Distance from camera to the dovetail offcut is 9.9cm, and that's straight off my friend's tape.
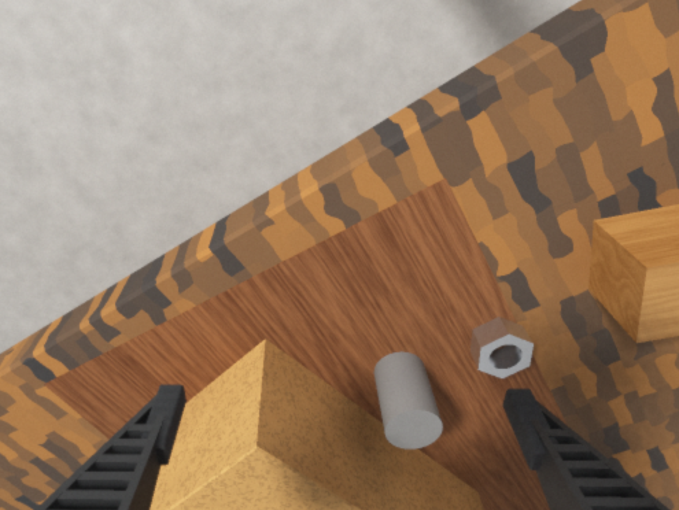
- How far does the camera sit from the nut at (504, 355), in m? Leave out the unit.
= 0.264
